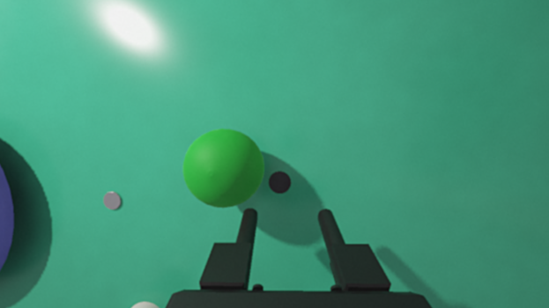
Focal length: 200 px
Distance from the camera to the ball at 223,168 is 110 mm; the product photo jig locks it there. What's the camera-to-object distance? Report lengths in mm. 110 mm
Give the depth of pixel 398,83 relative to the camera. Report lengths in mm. 150 mm
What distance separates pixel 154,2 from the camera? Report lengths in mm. 159 mm
